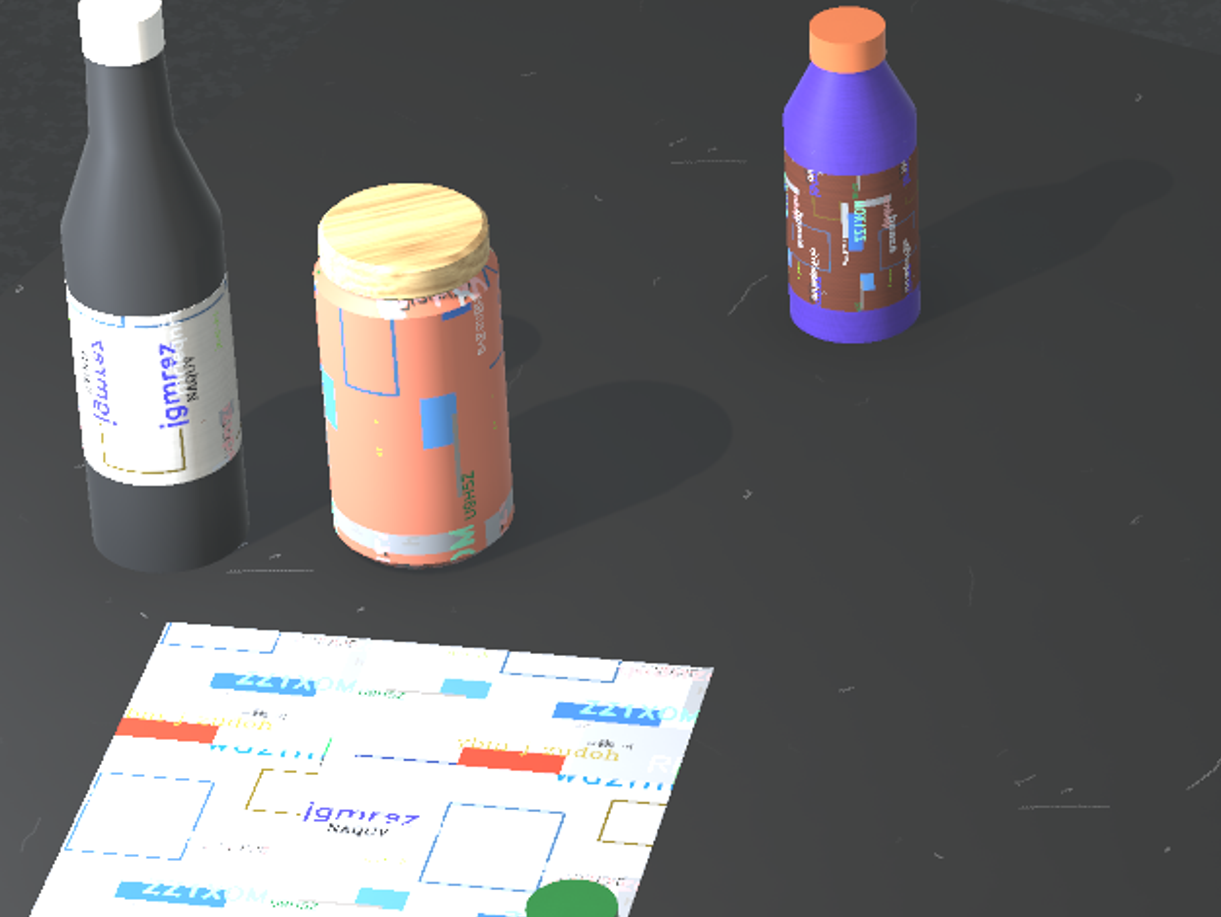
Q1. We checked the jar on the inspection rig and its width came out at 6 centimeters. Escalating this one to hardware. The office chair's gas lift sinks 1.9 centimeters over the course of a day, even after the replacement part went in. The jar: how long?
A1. 13 centimeters

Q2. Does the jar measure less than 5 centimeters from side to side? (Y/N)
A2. N

